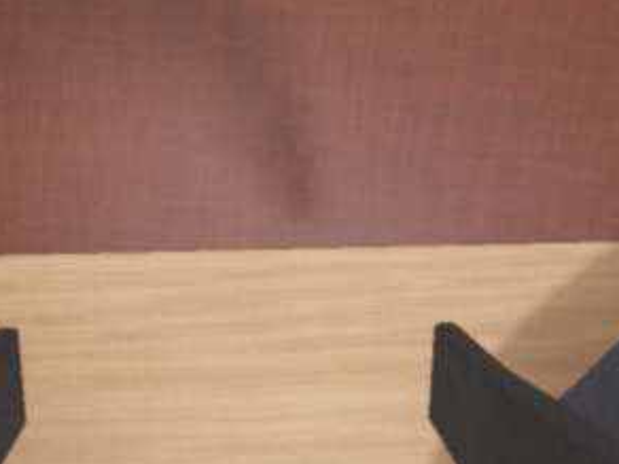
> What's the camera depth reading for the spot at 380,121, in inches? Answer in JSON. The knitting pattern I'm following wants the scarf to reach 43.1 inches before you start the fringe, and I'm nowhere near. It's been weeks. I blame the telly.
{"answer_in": 7.2}
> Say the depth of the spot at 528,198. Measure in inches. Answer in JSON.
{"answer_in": 7.7}
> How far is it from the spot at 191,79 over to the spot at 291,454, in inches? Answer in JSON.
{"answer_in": 4.2}
